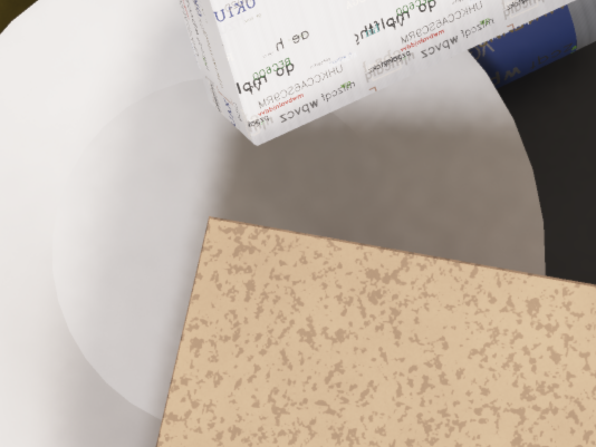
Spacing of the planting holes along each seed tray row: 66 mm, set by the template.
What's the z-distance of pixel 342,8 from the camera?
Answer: 772 mm
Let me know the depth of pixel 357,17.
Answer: 776 mm
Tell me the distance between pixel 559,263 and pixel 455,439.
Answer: 210 mm
